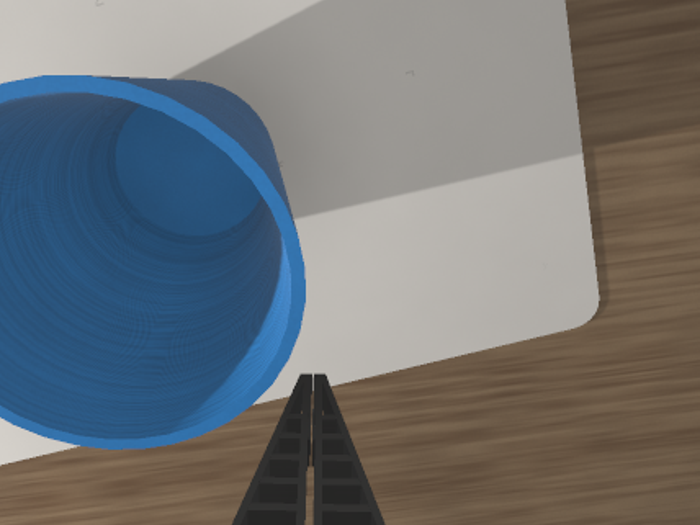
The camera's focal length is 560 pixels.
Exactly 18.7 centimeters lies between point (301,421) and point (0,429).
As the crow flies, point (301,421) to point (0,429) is 18.7 centimeters.
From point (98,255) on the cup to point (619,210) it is 18.8 centimeters.
